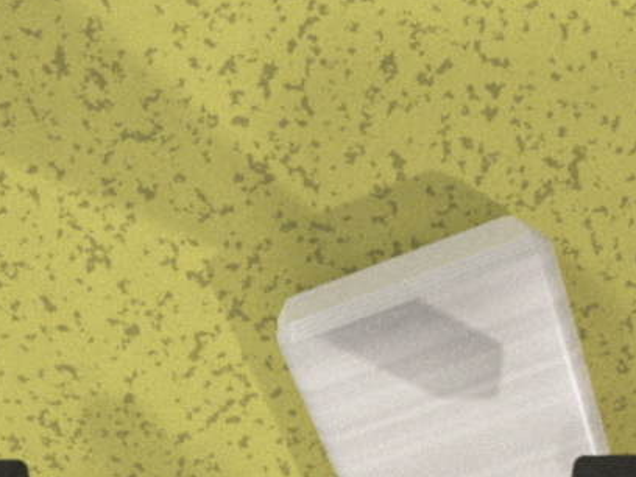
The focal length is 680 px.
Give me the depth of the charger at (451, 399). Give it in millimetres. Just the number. 94
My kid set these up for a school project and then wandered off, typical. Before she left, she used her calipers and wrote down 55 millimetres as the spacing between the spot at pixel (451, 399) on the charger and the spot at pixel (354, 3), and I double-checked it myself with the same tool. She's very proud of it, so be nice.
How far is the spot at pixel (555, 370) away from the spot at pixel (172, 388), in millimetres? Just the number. 58
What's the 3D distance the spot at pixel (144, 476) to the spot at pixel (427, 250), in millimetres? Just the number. 60
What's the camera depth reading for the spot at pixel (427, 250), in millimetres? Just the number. 97
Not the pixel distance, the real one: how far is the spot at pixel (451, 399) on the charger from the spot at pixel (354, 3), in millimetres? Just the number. 55
